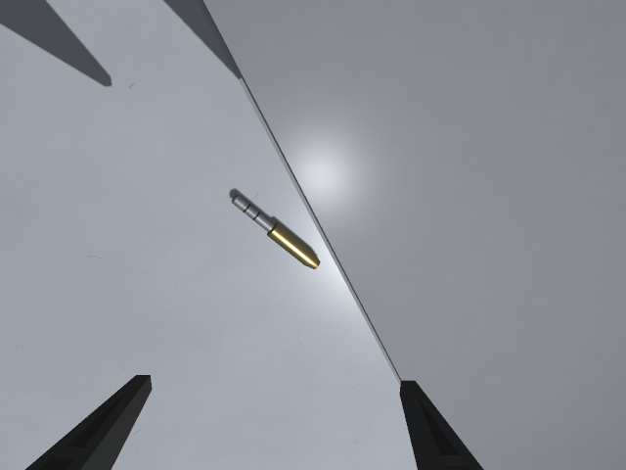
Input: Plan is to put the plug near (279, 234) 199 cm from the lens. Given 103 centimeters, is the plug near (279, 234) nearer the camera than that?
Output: Yep.
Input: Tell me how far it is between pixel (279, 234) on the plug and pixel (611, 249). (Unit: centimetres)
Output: 153.3
